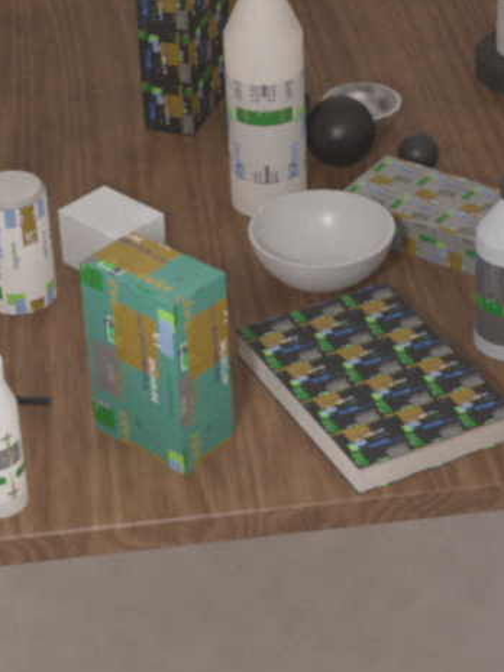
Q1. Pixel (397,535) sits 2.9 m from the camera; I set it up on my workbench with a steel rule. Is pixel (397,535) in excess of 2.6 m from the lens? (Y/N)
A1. Y.

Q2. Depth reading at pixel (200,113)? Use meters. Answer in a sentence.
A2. The depth is 2.4 m.

